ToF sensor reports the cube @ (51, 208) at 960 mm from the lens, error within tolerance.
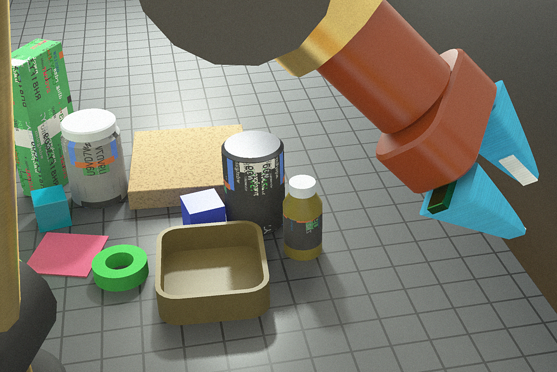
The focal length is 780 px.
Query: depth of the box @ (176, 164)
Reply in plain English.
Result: The depth is 1051 mm.
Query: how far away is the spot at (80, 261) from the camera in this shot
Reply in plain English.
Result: The depth is 918 mm.
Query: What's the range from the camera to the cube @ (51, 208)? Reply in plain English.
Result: 960 mm.
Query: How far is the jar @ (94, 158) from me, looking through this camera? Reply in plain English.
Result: It's 970 mm away.
